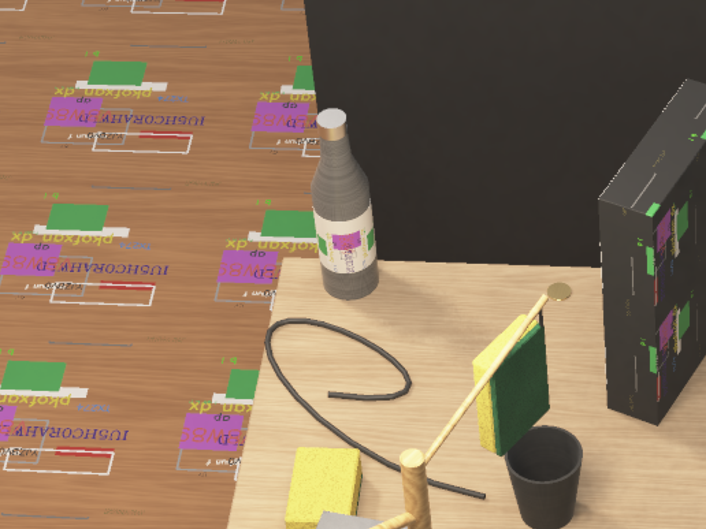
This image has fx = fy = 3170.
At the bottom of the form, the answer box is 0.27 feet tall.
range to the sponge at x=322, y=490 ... 10.1 feet
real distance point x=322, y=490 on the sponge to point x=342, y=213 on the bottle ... 1 foot
